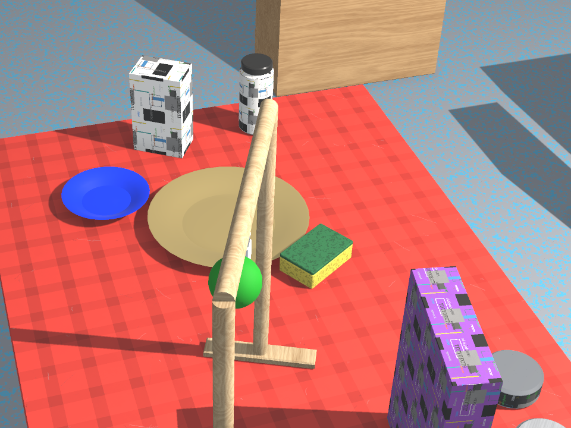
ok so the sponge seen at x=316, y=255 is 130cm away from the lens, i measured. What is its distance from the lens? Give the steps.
Depth ≈ 130.0 cm (given)
Answer: 130.0 cm
